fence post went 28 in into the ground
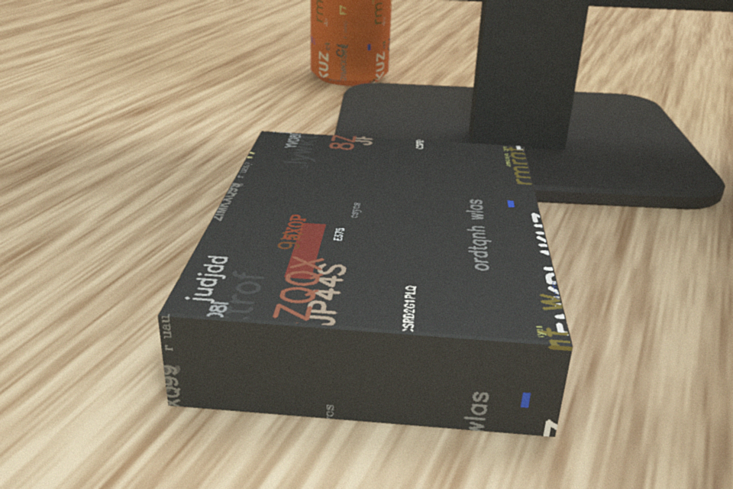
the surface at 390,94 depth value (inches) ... 21.3
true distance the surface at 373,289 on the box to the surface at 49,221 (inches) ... 7.8
